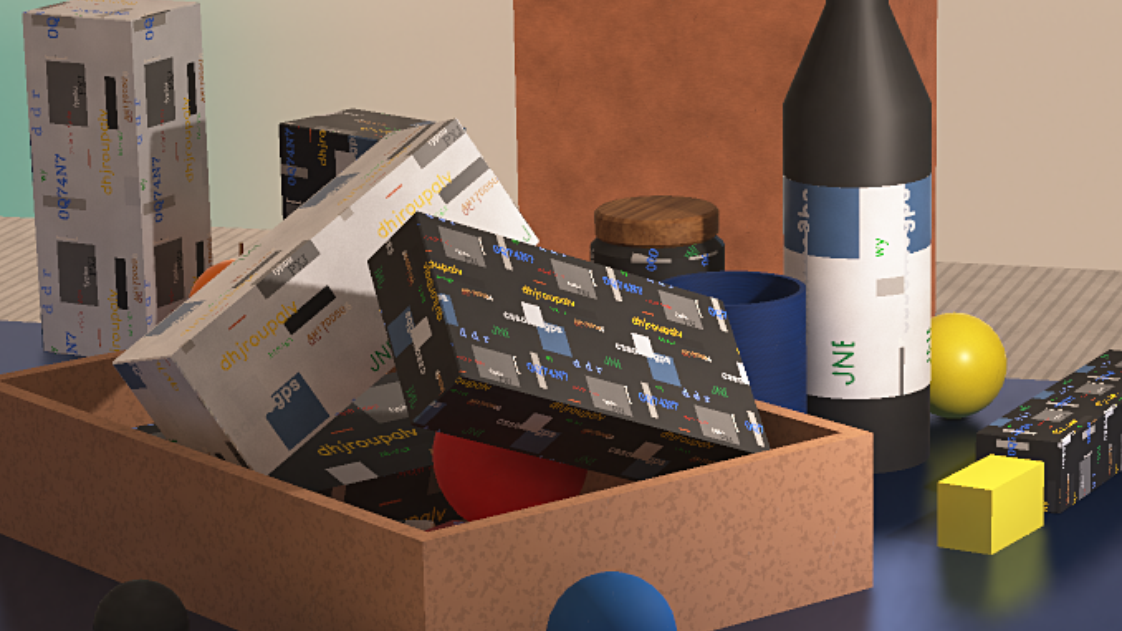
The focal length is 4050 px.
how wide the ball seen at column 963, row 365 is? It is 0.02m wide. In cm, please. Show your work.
True span = 2.0 cm (given)
No estimate is needed, so the answer is 2.0 cm.
